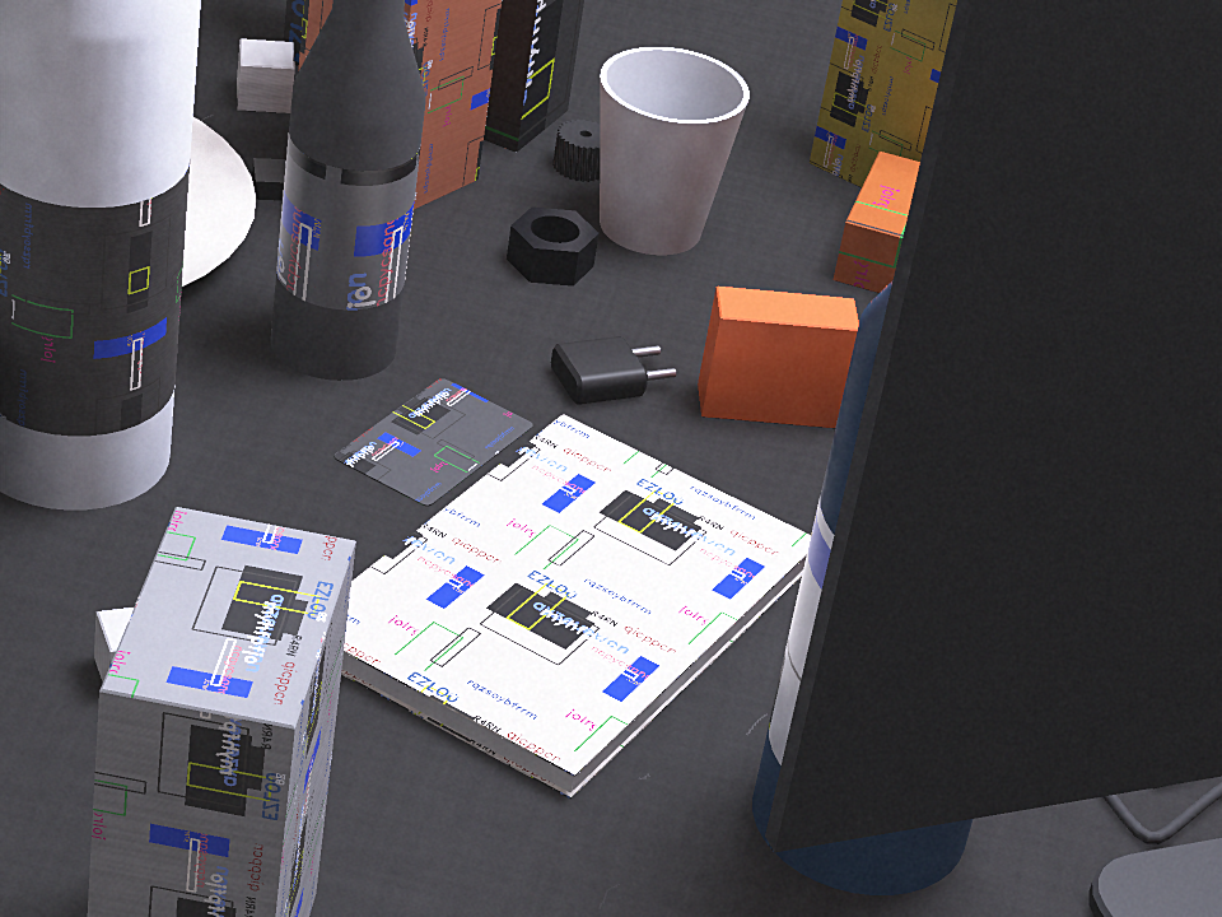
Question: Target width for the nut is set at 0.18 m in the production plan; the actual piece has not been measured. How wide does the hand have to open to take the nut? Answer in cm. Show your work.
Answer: Depth: about 152.9 cm
Edges: (509, 242), (596, 250)
Apparent size = sqrt((596 - 509)^2 + (250 - 242)^2) = 87 px
Focal length: about 3070 px
Real size = depth * apparent size / focal length = 152.9 * 87 / 3070 = 4.3 cm
